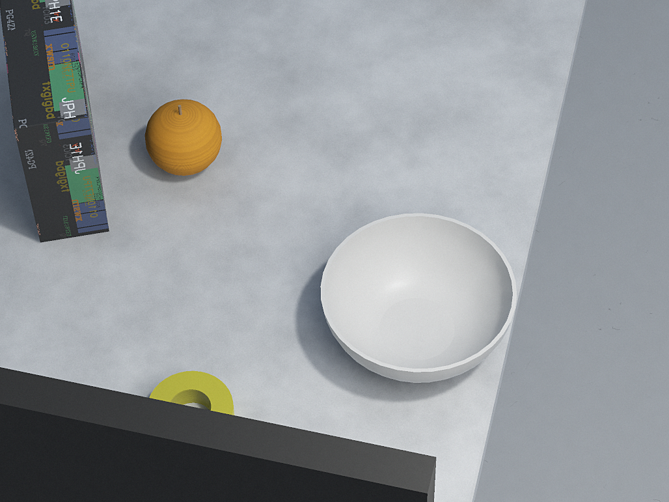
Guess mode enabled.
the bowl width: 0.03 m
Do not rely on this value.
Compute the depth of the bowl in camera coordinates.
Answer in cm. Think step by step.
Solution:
Real size ≈ 14.8 cm
Edges: (321, 297), (516, 297)
Size in pixels = 516 - 321 = 195 px
Focal length ≈ 1870 px
Depth = focal length × real size / size in pixels = 1870 × 14.8 / 195 = 141.9 cm
